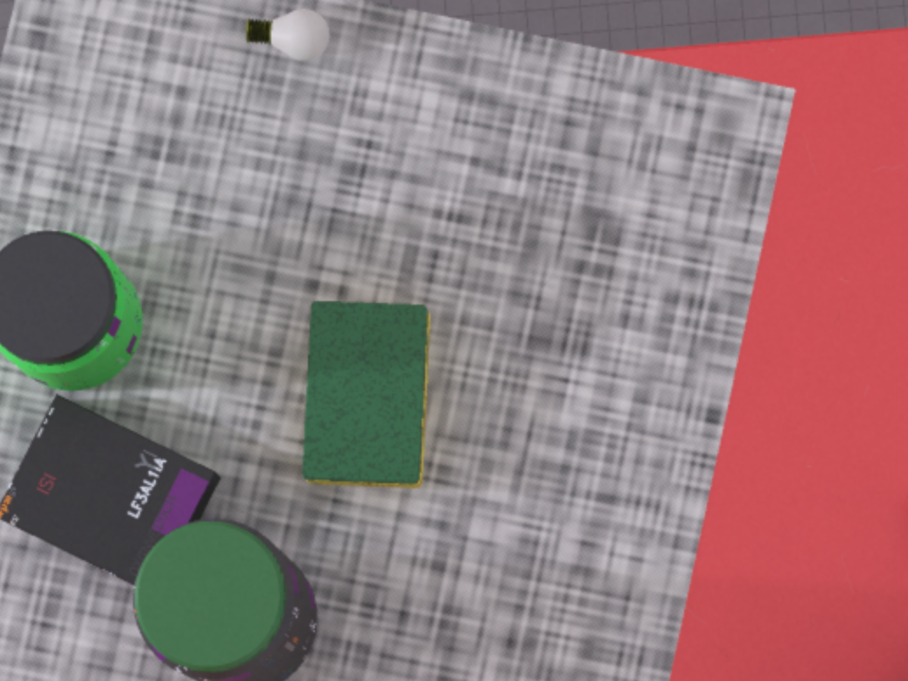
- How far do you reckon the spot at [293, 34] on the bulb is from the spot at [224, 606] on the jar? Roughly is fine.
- 1 foot
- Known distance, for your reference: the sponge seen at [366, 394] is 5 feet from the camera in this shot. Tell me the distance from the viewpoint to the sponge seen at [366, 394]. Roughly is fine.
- 5 feet
